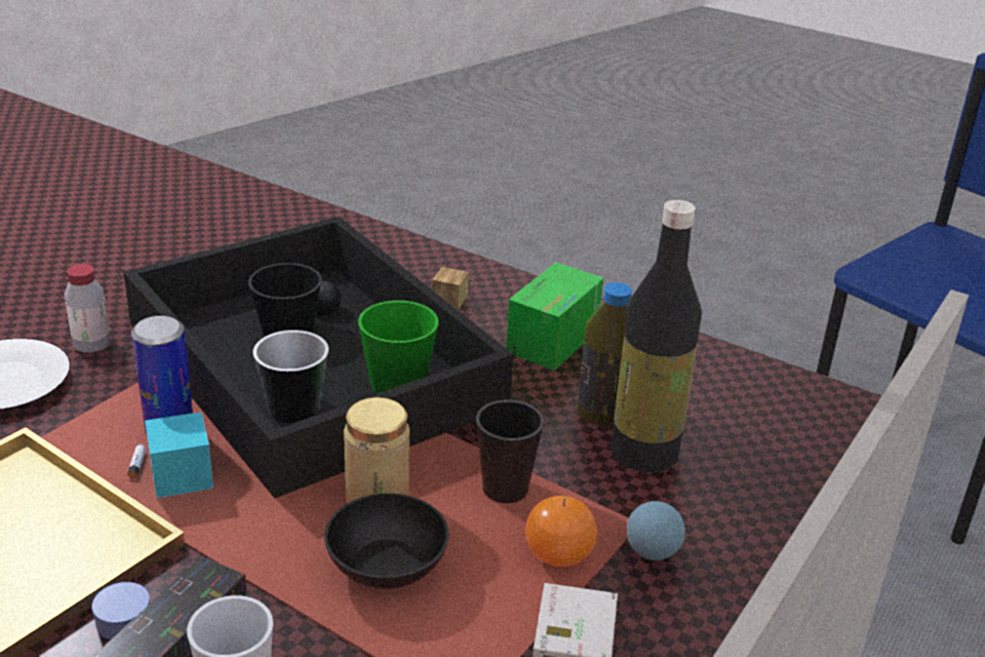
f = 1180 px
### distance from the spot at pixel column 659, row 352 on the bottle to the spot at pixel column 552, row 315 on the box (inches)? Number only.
9.1

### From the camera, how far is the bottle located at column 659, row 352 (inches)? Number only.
47.1

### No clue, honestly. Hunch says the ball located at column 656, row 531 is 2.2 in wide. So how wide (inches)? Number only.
2.1

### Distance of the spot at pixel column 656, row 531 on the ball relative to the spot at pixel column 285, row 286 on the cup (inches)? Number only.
23.6

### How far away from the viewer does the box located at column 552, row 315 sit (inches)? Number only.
55.2

